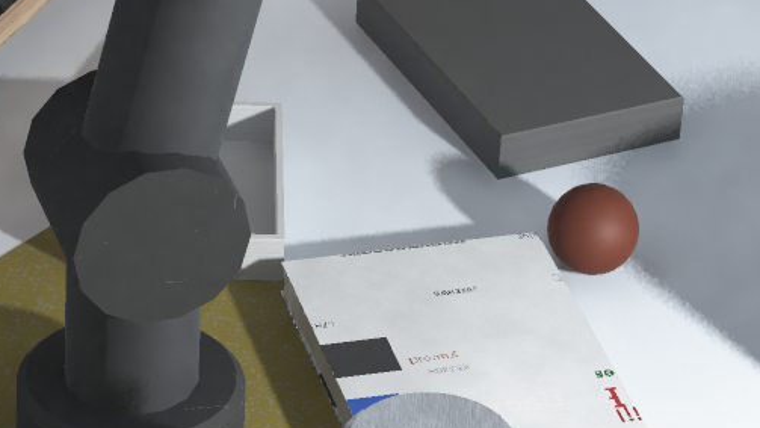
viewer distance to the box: 1.91 metres.
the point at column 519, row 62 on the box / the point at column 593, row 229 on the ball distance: 0.16 metres.
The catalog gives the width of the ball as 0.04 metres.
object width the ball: 0.04 metres.
